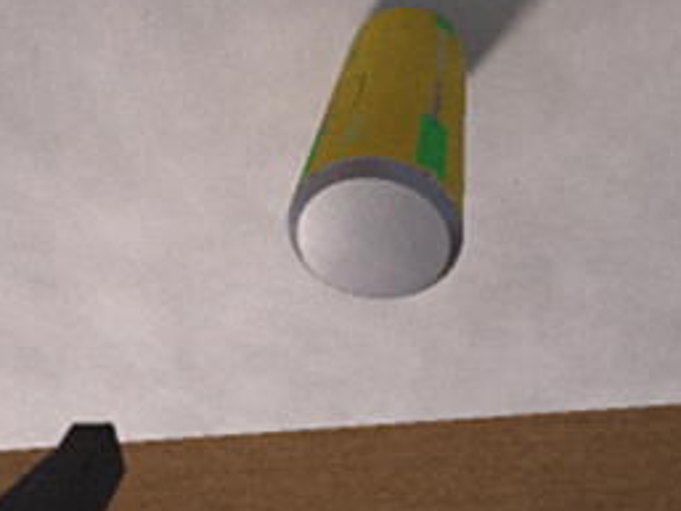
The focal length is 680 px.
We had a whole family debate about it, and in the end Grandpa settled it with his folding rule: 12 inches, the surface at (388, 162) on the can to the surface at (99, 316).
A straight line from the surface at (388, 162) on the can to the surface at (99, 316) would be 12 inches long.
